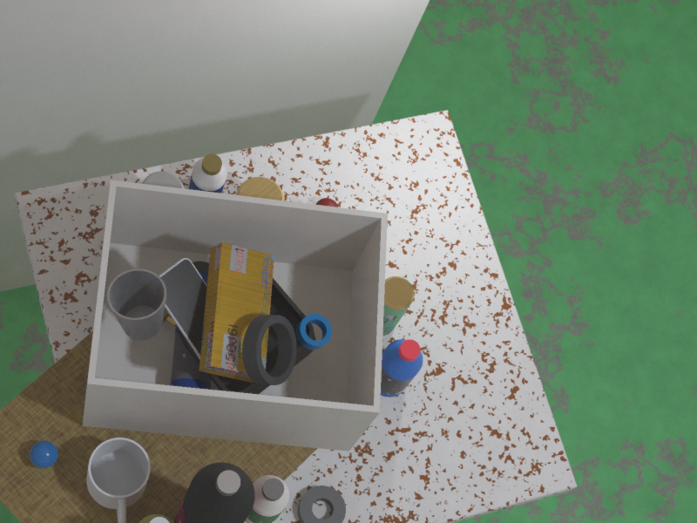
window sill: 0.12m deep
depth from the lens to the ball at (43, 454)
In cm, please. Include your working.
True size ≈ 3.8 cm
Edges: (30, 454), (57, 454)
Size in pixels = 57 − 30 = 27 px
Focal length ≈ 1520 px
Depth = focal length × true size / size in pixels = 1520 × 3.8 / 27 = 213.9 cm
